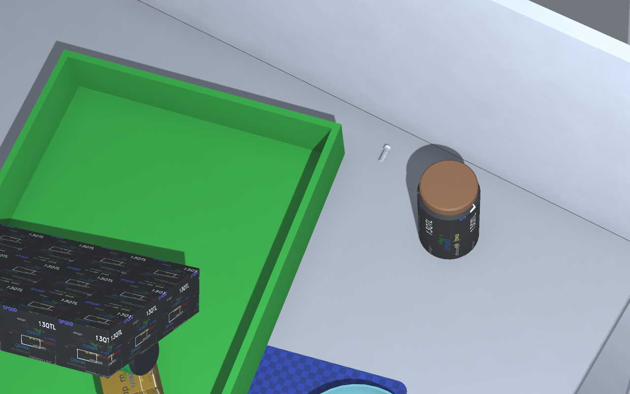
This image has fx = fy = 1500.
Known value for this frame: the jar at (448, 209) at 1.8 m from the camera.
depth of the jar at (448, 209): 1.8 m
